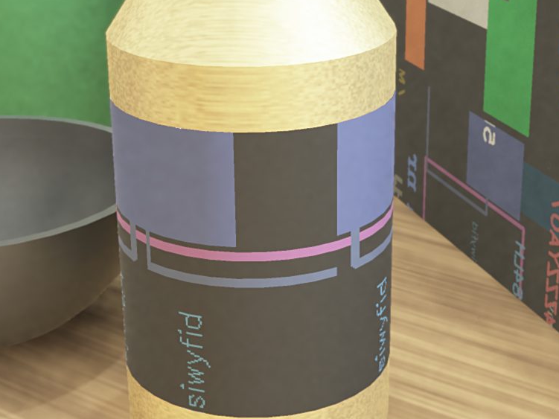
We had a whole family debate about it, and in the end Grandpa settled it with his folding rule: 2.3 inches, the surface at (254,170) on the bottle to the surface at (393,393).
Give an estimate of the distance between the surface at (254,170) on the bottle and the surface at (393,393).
2.3 inches

